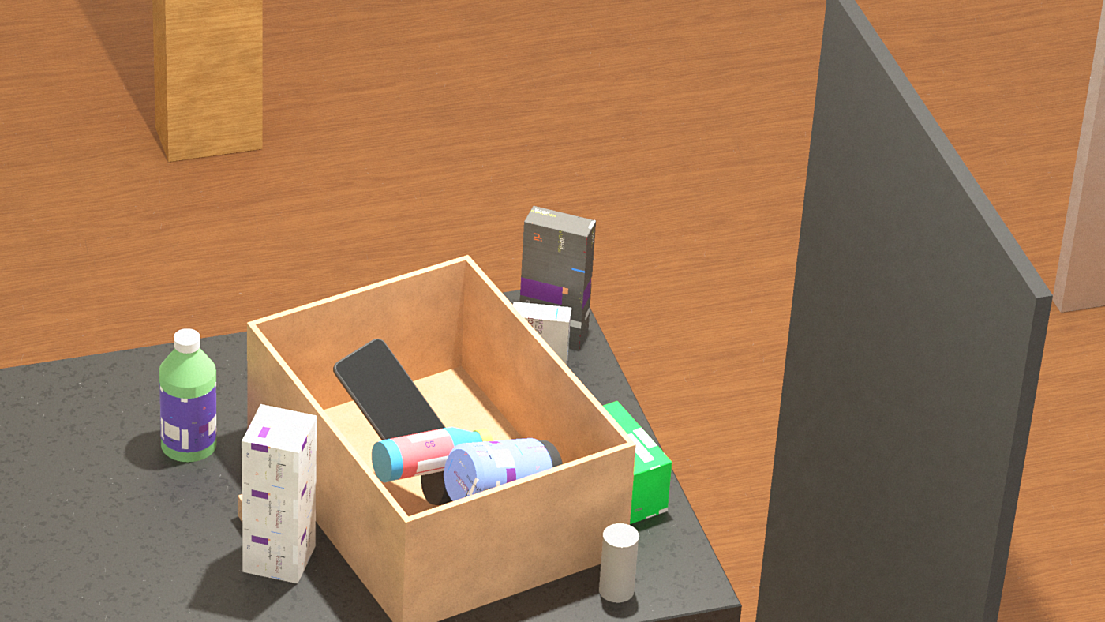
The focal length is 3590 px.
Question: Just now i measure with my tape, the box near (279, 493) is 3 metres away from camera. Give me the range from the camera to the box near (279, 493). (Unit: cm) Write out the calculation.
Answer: Distance from the camera = 300.0 cm (as stated)
No estimate is needed, so the answer is 300.0 cm.
